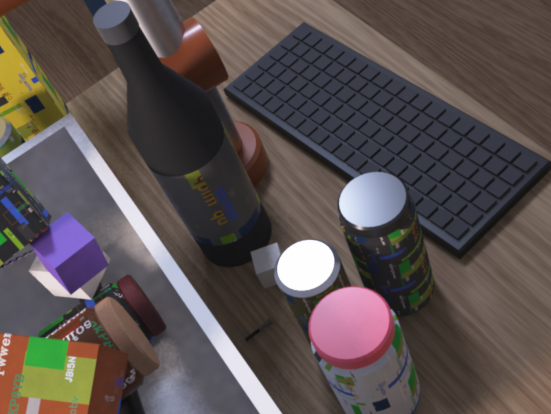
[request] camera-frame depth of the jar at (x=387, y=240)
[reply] 66.2 cm.
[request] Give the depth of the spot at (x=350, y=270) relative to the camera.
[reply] 80.4 cm.
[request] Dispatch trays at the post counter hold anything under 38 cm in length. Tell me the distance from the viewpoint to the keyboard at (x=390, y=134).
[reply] 86.5 cm.
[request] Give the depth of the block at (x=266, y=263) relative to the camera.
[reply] 80.2 cm.
